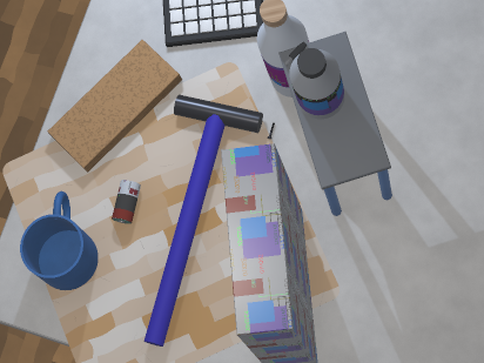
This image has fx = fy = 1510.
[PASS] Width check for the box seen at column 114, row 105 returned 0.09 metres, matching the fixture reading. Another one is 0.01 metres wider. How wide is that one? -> 0.1 metres
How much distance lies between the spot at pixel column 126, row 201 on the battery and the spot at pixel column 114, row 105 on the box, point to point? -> 0.15 metres
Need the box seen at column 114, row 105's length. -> 0.2 metres
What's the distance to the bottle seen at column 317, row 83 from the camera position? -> 1.93 metres
